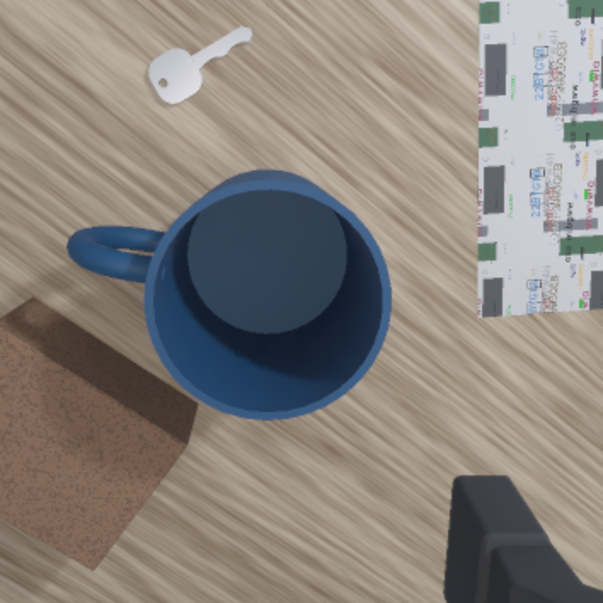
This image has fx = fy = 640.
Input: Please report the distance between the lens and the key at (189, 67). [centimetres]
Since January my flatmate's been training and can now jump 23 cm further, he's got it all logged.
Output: Somewhere near 28 cm.
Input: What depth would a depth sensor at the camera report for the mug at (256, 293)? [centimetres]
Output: Somewhere near 30.5 cm.
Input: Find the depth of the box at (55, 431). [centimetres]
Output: About 26.9 cm.
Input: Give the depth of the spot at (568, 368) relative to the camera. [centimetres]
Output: 32.7 cm or so.
